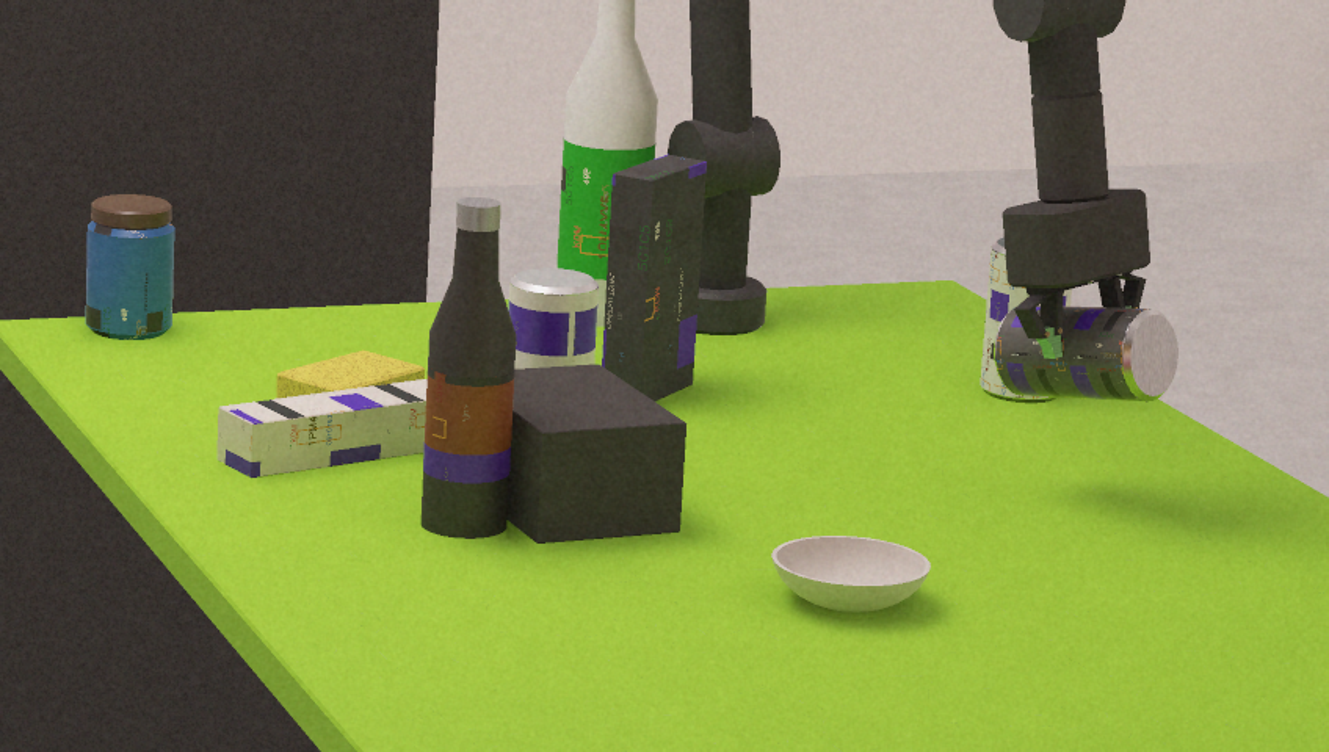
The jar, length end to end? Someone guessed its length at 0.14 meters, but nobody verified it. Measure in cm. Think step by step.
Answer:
Depth ≈ 326.7 cm
Edge pixels: (130, 195), (130, 339)
Apparent size = 339 - 195 = 144 px
Focal length ≈ 4110 px
Physical size = depth × apparent size / focal length = 326.7 × 144 / 4110 = 11.4 cm
